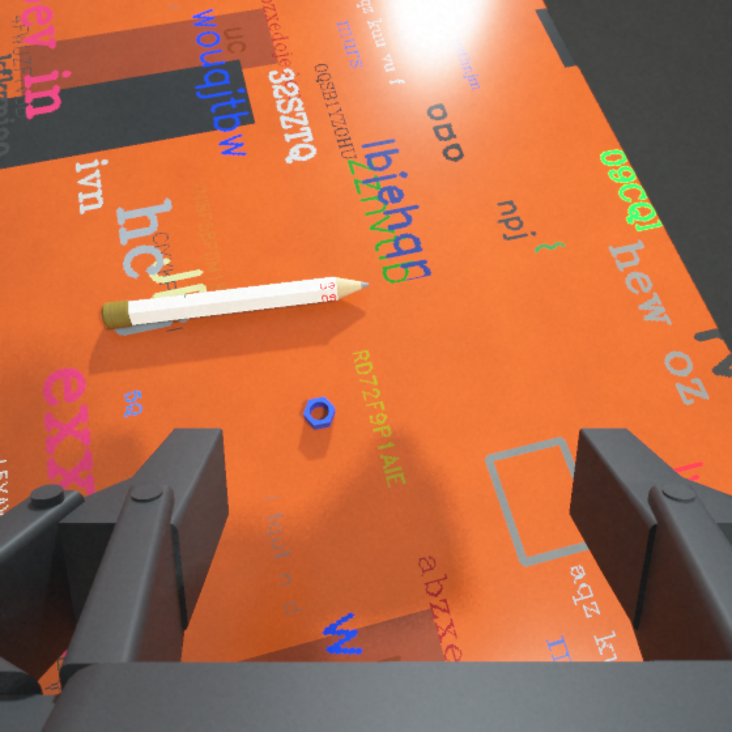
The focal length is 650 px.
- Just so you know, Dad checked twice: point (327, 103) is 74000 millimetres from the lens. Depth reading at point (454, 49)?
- Close to 303 millimetres.
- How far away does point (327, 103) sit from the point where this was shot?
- I think there's been a mix-up: it looks like 288 millimetres, not 74000 millimetres.
